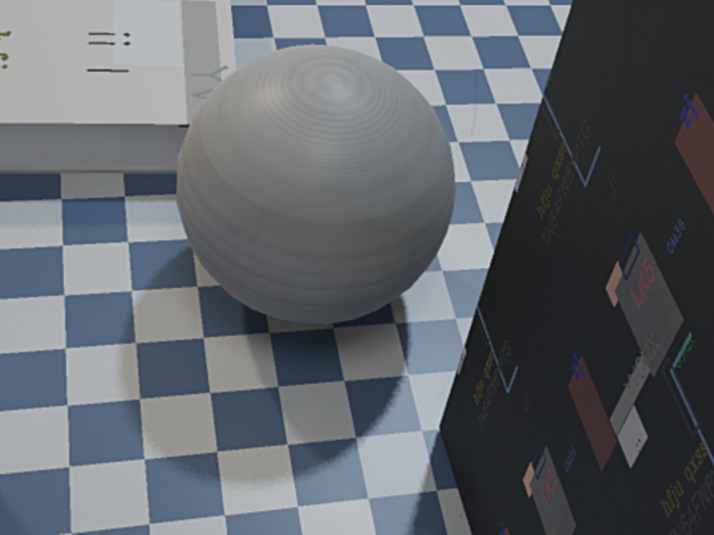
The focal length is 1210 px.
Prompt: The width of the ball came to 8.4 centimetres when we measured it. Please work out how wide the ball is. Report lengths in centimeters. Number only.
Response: 8.4

